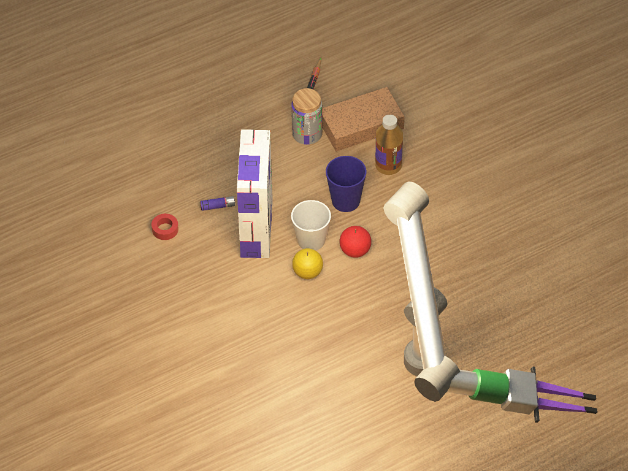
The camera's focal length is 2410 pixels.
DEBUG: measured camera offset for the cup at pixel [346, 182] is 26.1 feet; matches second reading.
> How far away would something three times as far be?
78.3 feet
